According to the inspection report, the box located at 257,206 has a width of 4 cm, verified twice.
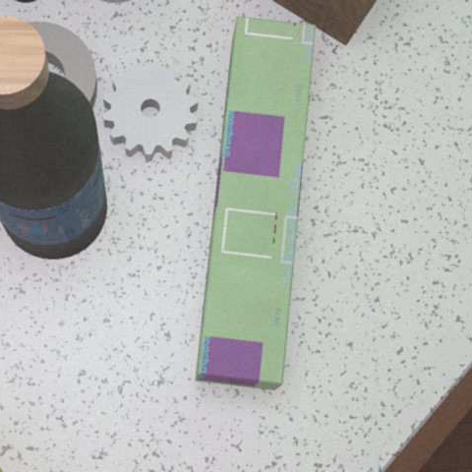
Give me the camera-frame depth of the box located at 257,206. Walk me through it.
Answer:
True size = 4.0 cm (from the question)
Edges: (214, 198), (298, 208)
Size in pixels = √((298 − 214)² + (208 − 198)²) = 85 px
Focal length ≈ 1150 px
Depth = focal length × true size ÷ size in pixels = 1150 × 4.0 ÷ 85 = 54.1 cm
